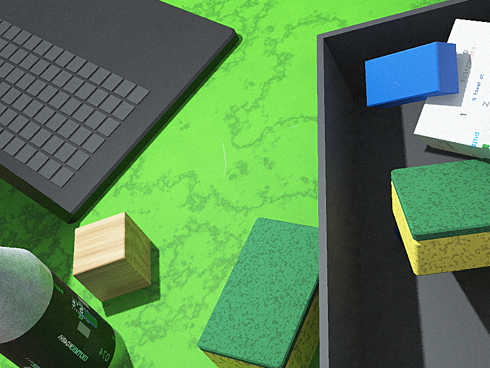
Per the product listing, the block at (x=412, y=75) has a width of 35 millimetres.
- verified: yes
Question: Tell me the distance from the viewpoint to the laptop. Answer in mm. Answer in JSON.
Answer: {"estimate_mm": 851}

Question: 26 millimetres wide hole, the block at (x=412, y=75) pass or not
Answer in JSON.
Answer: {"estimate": false}

